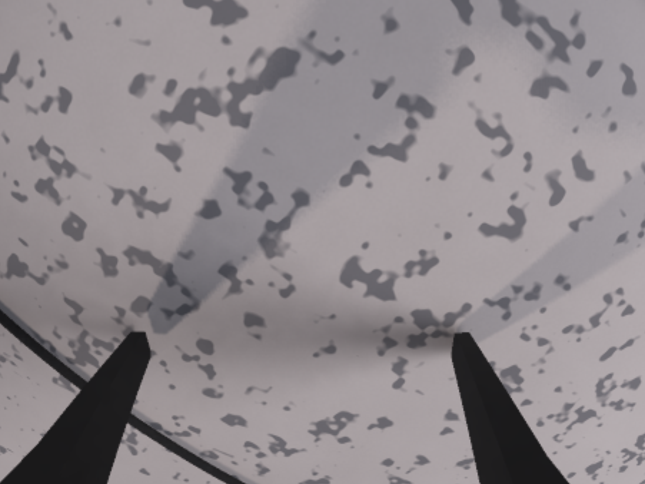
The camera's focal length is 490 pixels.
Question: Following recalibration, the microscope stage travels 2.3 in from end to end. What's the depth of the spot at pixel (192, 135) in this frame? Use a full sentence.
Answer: The camera depth at the spot at pixel (192, 135) is 3.6 in.

